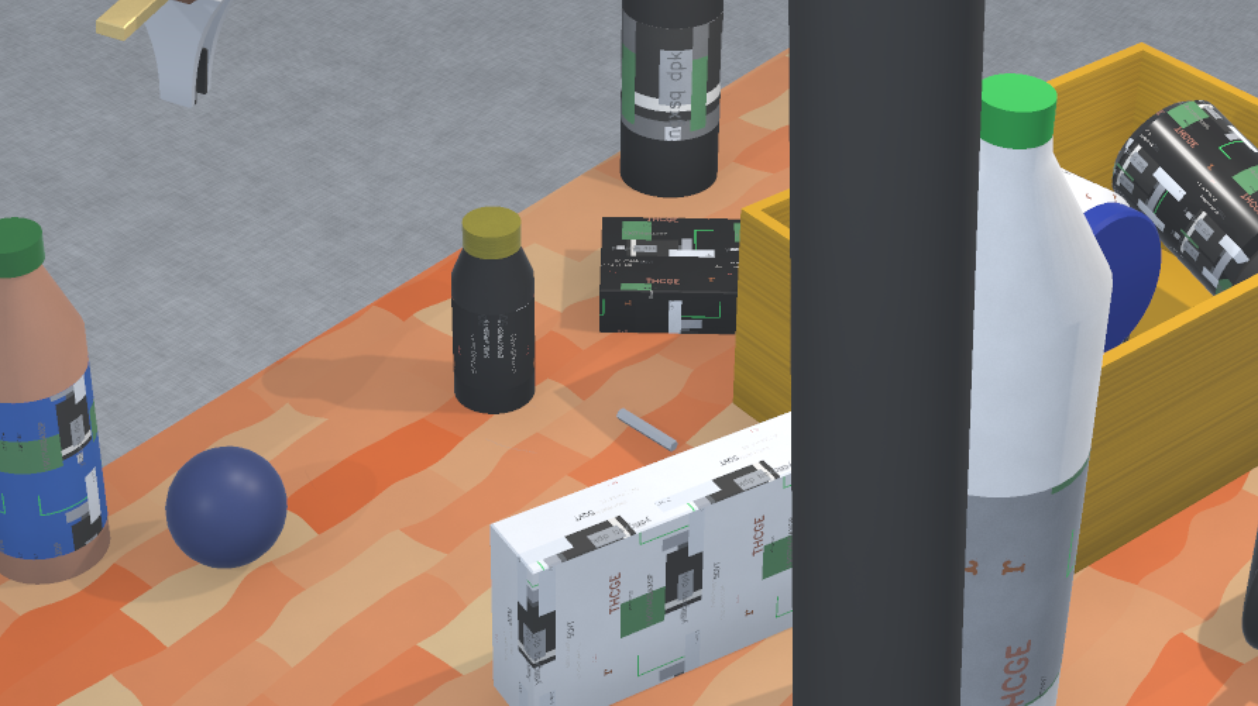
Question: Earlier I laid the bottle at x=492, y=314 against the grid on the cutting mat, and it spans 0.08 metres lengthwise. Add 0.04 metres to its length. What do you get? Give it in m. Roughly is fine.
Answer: Going by the figure you gave, it's 0.12 metres.

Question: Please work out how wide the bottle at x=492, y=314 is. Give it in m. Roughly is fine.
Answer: 0.03 metres wide.

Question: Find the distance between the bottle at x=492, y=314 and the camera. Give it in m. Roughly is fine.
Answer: 0.83 metres.

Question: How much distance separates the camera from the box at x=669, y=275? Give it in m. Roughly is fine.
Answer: That's 0.9 metres.

